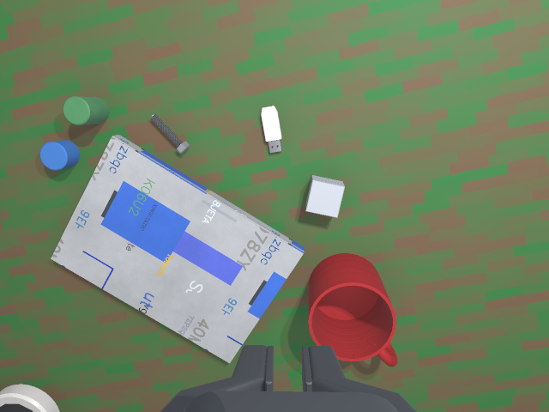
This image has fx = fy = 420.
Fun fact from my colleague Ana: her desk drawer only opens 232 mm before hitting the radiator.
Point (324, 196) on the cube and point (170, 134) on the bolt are 169 mm apart.
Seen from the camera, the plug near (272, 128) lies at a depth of 425 mm.
